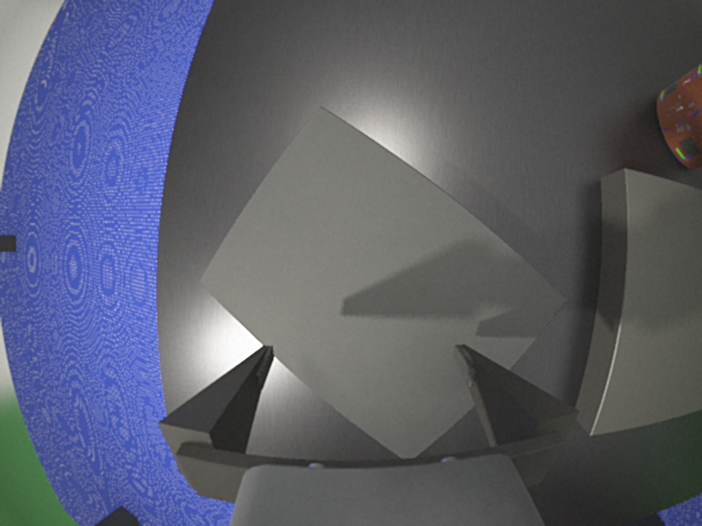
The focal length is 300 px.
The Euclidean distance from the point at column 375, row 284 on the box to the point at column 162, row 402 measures 146.7 centimetres.
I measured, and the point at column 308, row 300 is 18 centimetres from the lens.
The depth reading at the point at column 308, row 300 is 18 centimetres.
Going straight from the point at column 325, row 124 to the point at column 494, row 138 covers 11.2 centimetres.
